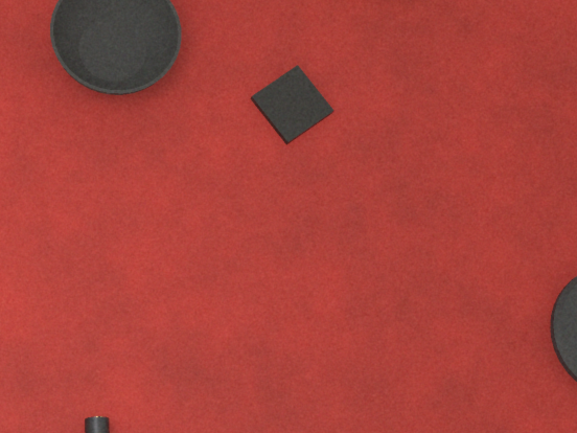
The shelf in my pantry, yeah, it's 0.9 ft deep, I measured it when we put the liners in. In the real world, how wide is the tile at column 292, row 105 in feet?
Roughly 0.2 ft

